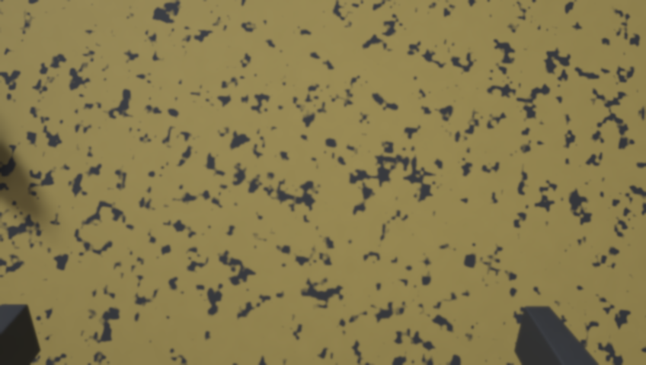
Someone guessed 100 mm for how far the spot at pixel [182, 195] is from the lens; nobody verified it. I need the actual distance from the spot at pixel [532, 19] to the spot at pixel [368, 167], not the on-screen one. Roughly 67 mm.
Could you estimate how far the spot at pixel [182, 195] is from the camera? Roughly 131 mm.
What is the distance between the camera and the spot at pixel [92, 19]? Roughly 136 mm.
